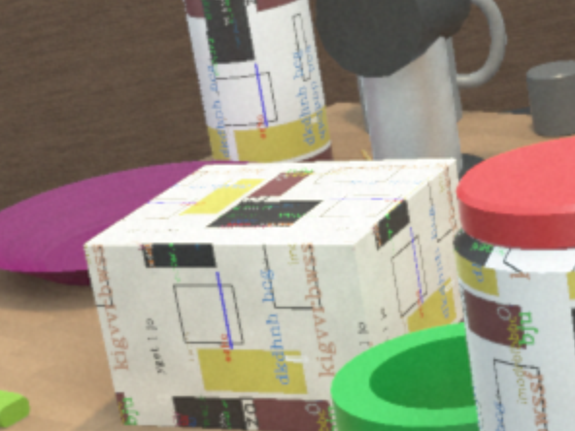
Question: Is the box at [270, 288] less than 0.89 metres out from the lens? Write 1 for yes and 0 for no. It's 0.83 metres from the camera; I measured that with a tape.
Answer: 1.

